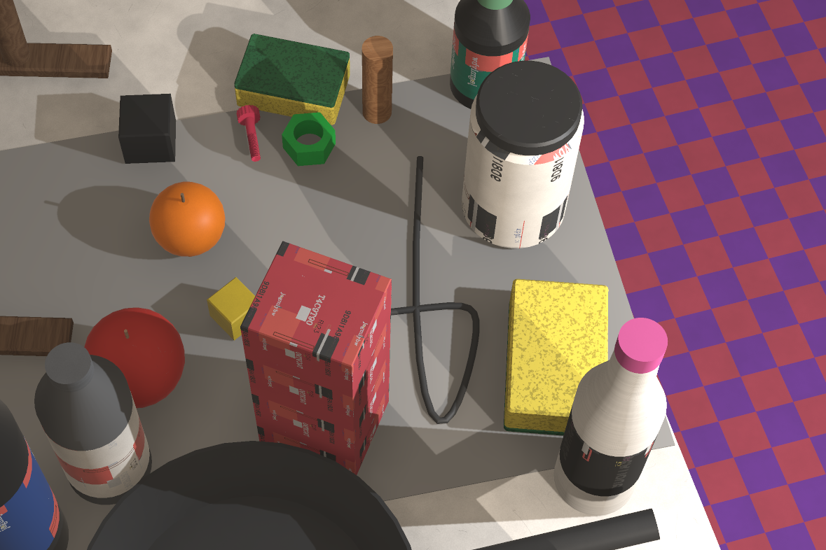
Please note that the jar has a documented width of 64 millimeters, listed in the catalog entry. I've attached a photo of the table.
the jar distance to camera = 871 millimeters
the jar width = 64 millimeters
